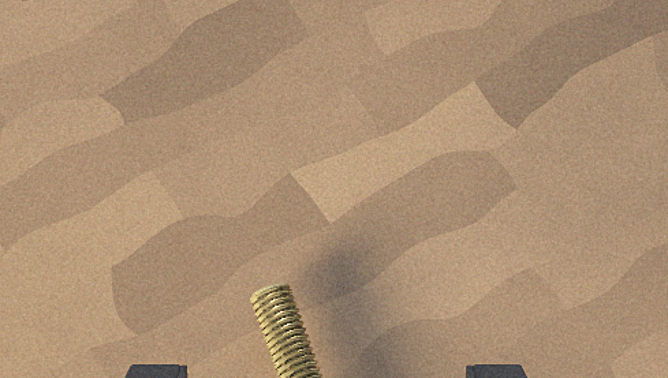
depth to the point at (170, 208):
24.2 cm
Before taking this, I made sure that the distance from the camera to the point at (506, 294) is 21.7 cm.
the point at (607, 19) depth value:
24.5 cm
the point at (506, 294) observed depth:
21.7 cm
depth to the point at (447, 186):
22.7 cm
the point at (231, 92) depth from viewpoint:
23.8 cm
